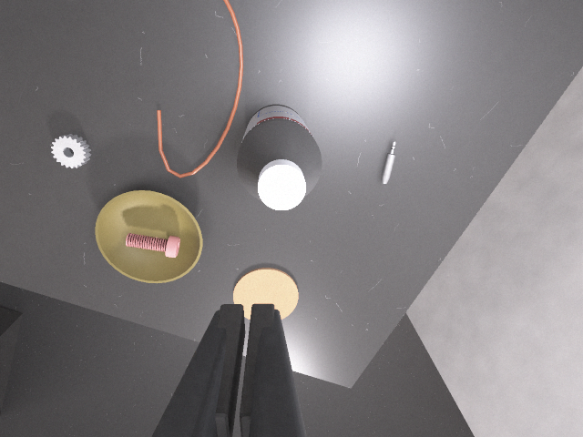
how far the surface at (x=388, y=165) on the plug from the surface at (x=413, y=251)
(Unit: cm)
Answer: 12.7 centimetres.
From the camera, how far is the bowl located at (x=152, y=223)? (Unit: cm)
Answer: 40.9 centimetres.
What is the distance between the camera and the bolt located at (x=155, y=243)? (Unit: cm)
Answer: 39.7 centimetres.
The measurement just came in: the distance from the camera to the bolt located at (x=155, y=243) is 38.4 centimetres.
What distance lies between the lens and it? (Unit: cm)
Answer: 38.4 centimetres.
